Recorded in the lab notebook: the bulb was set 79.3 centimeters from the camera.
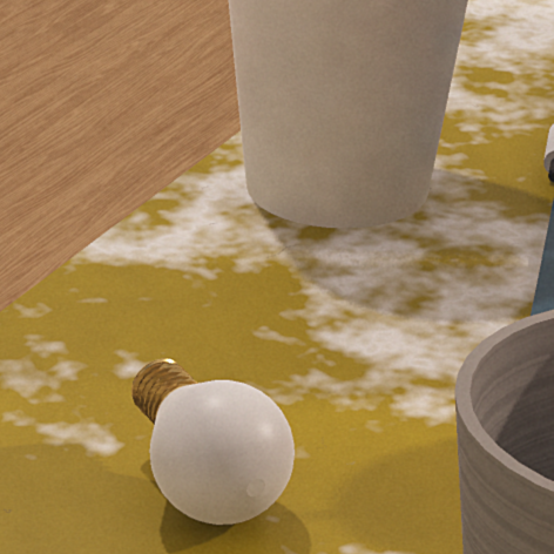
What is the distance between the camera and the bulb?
79.3 centimeters
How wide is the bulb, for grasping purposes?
4.5 centimeters
